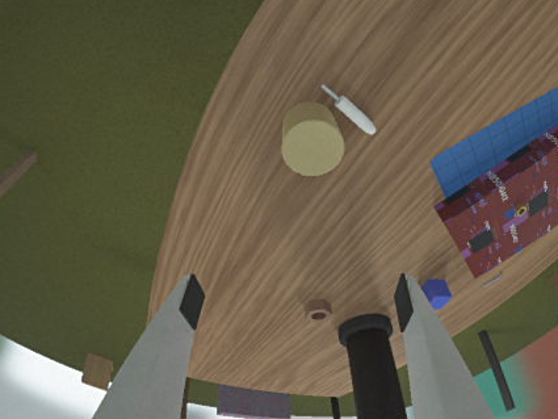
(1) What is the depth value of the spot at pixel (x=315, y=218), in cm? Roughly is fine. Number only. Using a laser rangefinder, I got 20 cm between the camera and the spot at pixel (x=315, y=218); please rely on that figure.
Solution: 20
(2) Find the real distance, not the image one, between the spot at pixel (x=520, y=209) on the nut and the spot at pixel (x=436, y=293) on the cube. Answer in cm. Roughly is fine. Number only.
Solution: 12
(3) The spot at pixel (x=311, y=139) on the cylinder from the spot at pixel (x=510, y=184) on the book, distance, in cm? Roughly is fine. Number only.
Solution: 15
